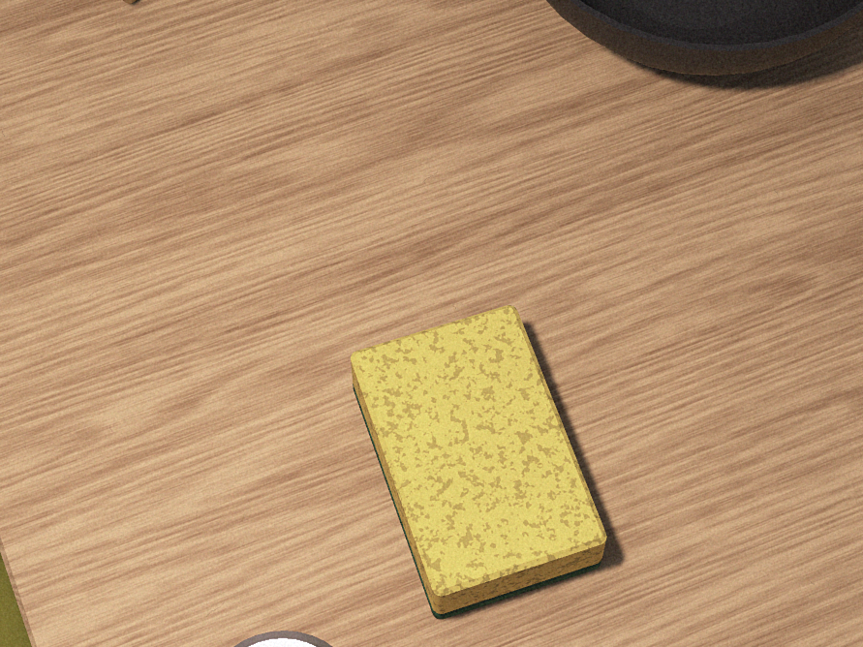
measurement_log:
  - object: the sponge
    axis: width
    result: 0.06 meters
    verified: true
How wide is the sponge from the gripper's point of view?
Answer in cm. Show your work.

Actual size = 6.0 cm (as stated)
There's nothing to calculate: the width is 6.0 cm.
